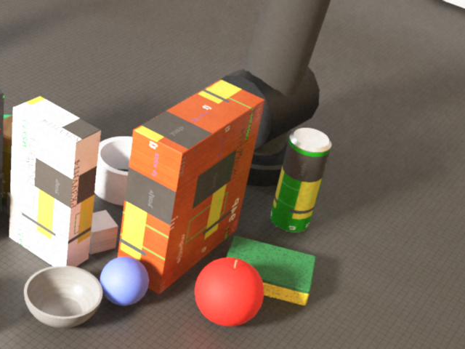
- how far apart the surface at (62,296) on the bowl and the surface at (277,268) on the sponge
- Approximately 252 mm
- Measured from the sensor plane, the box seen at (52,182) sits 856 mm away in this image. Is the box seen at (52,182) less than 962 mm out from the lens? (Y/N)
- Y
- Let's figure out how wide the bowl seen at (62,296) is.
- Approximately 75 mm
